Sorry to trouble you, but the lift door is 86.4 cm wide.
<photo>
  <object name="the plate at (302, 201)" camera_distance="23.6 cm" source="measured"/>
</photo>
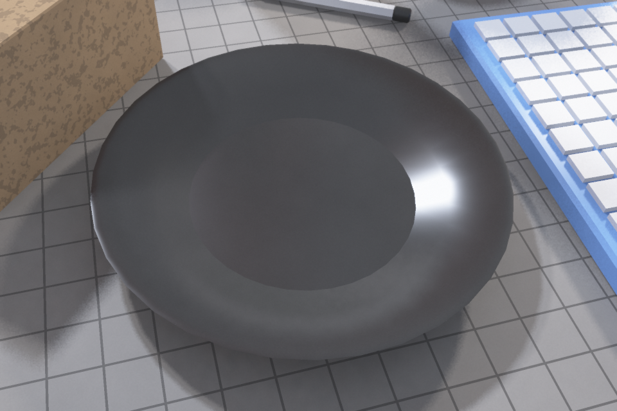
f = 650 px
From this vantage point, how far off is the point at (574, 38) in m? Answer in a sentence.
The camera is 0.291 m from the point at (574, 38).
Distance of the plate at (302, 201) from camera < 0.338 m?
Yes.
